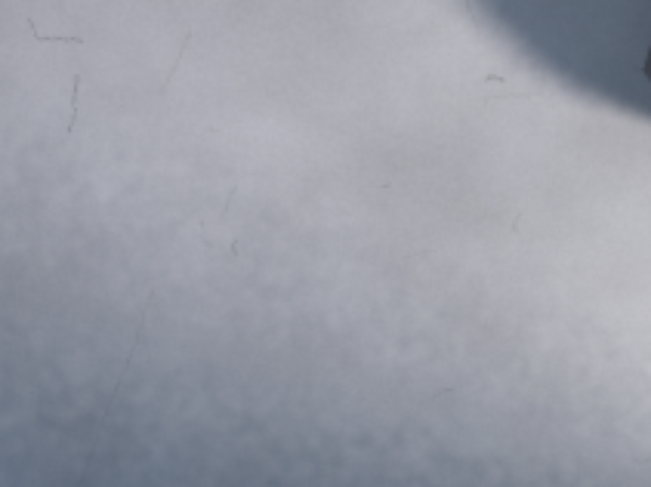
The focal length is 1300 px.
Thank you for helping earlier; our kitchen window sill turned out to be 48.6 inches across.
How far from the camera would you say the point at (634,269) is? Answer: The point at (634,269) sits about 9.9 inches away.
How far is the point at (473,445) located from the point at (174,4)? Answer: Somewhere around 4.2 inches.
